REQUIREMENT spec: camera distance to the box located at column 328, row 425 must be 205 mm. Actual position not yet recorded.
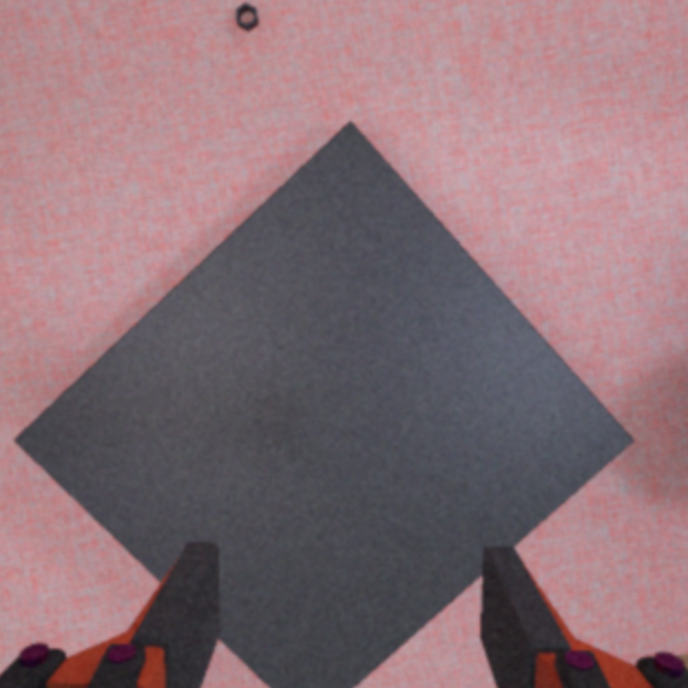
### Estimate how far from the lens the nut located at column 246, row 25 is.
About 265 mm

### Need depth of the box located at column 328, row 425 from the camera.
About 262 mm

